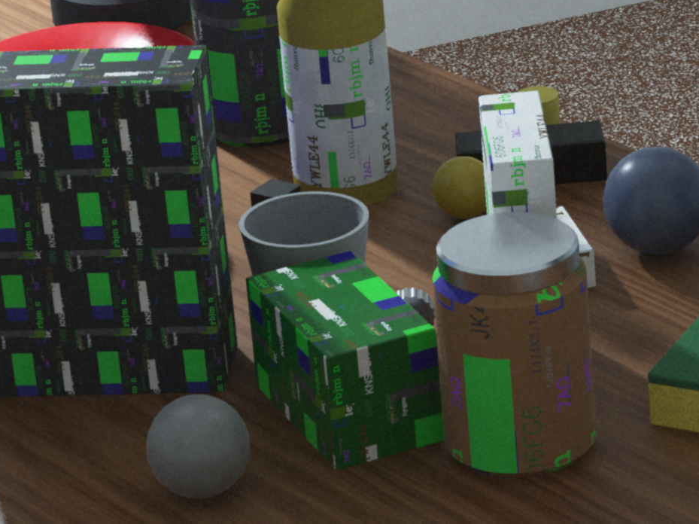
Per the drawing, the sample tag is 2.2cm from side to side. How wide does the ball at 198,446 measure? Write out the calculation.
Distance from the camera ≈ 191.7 cm
Endpoints: (146, 446), (249, 446)
Size in pixels = 249 − 146 = 103 px
Focal length ≈ 3510 px
Physical size = distance from the camera × size in pixels ÷ focal length = 191.7 × 103 ÷ 3510 = 5.6 cm
